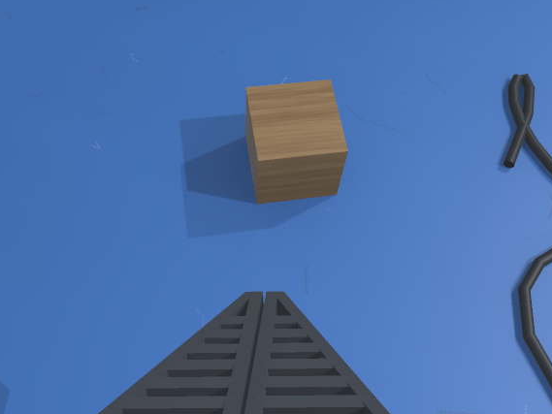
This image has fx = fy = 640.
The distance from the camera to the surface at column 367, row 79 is 0.26 m.
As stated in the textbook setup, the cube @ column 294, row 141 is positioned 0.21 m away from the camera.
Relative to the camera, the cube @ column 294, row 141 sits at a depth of 0.21 m.
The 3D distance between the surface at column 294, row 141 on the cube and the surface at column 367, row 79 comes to 0.067 m.
